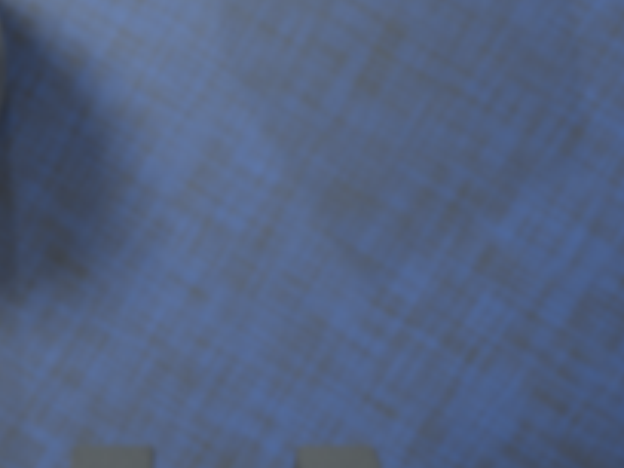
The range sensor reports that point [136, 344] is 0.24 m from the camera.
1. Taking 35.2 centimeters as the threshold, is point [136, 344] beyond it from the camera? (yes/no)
no
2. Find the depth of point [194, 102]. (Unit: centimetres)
That's 23.5 centimeters.
